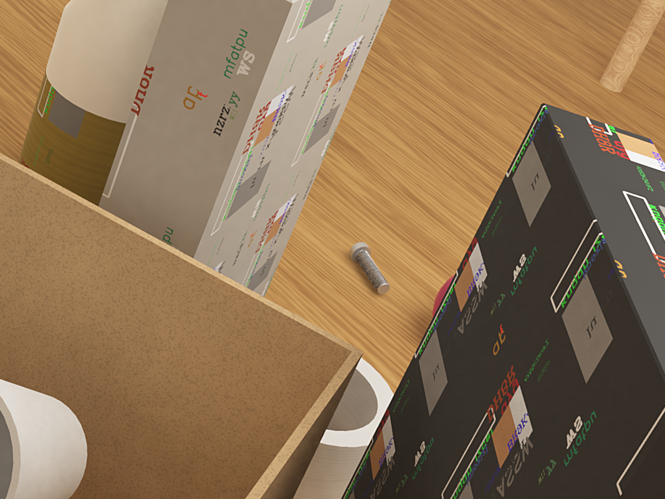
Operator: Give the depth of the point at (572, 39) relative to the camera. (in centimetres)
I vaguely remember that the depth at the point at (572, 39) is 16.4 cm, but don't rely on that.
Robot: 167.3 cm
